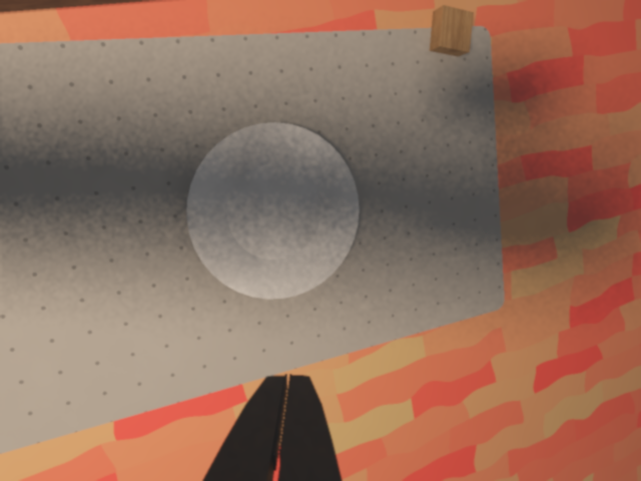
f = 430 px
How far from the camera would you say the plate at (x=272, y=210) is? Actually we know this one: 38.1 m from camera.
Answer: About 38.1 cm, going by the photo. Is 38.1 m a typo?
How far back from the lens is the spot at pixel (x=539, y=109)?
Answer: 47.1 cm
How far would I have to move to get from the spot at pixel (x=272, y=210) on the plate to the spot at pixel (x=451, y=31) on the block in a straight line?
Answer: 23.5 cm
